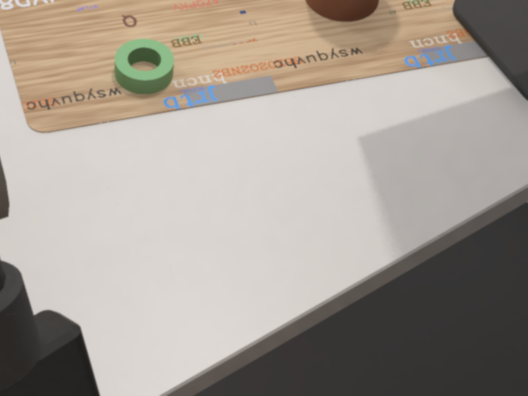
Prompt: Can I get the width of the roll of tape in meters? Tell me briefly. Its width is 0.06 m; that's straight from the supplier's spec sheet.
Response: 0.06 m wide.

